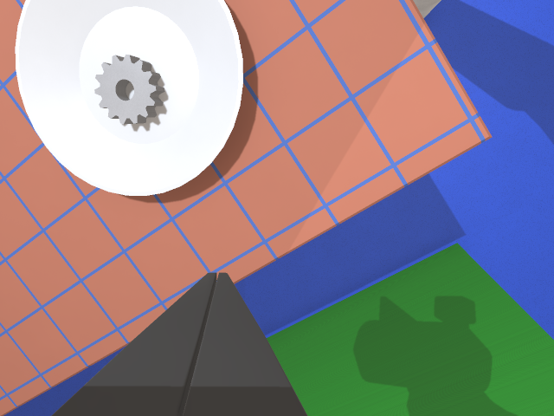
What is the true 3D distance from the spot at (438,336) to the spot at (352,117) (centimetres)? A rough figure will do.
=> Around 52 centimetres
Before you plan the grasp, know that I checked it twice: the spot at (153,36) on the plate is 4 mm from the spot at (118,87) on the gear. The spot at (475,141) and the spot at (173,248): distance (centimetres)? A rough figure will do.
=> Around 23 centimetres
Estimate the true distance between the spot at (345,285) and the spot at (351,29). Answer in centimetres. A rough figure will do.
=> Around 77 centimetres
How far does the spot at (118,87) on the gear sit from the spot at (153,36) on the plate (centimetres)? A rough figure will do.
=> 4 mm can't be right. It looks like about 4 centimetres.
